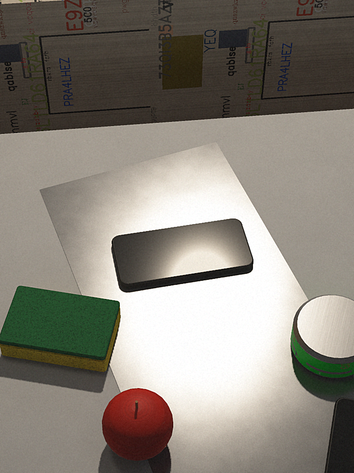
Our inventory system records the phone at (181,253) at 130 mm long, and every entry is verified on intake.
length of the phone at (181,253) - 130 mm
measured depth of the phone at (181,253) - 934 mm
